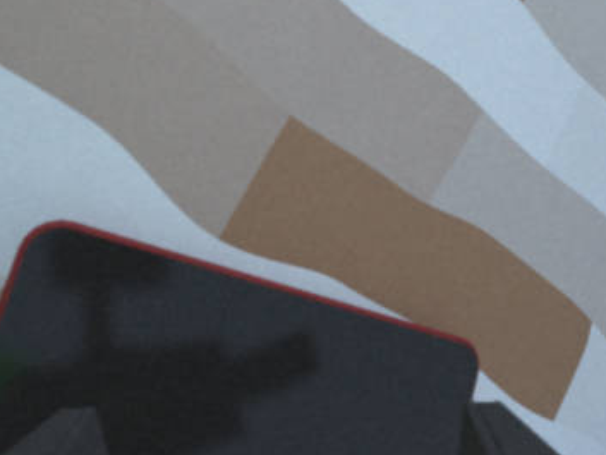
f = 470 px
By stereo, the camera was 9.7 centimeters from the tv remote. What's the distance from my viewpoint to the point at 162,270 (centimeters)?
About 12.3 centimetres

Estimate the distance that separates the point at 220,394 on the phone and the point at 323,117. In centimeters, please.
About 8.9 centimetres

